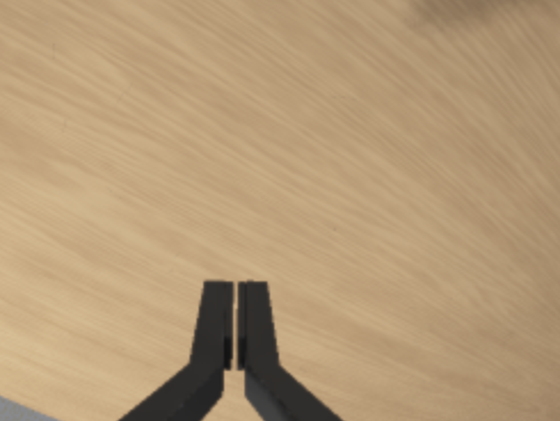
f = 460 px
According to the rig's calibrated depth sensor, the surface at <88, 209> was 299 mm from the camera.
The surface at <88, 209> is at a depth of 299 mm.
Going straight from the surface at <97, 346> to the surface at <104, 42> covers 293 mm.
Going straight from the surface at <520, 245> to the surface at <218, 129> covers 257 mm.
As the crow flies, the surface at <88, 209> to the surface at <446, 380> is 410 mm.
